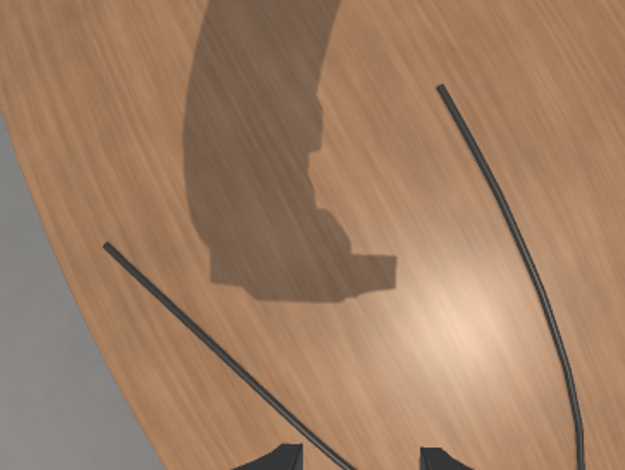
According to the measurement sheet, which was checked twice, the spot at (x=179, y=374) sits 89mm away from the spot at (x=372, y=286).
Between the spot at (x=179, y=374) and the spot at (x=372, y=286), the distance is 89mm.
